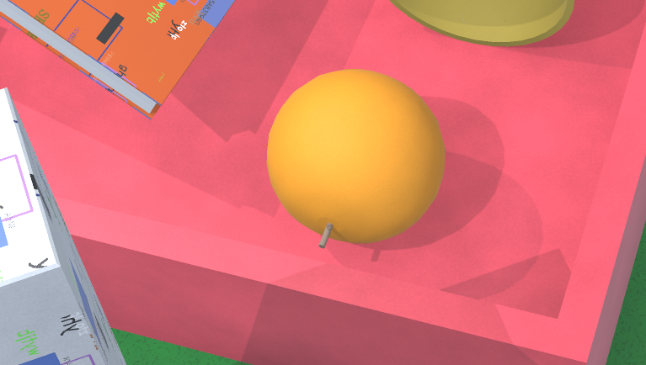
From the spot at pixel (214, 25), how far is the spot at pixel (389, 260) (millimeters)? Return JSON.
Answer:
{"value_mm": 119}
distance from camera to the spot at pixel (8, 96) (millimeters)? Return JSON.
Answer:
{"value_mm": 455}
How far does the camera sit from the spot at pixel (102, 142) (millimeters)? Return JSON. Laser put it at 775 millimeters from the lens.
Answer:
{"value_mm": 775}
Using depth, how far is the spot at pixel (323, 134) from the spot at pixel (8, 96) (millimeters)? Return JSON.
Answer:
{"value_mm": 242}
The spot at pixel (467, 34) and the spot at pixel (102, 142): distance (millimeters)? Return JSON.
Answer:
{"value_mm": 165}
